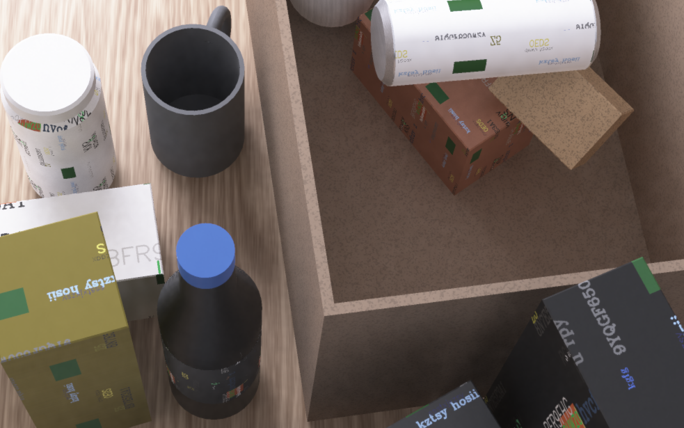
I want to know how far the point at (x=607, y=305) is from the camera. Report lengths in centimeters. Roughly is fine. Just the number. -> 66
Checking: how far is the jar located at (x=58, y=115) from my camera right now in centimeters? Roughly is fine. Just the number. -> 86
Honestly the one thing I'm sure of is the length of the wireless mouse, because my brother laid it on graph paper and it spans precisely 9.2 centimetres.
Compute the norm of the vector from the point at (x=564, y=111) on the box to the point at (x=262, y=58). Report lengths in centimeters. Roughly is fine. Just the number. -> 20
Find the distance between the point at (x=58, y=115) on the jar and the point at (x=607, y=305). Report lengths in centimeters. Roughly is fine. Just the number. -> 37
